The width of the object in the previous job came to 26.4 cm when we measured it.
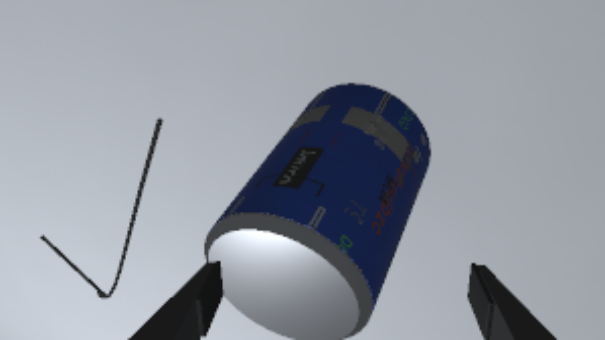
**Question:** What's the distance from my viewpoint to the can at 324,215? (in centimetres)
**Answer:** 18.9

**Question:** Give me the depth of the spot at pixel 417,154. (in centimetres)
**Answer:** 24.5

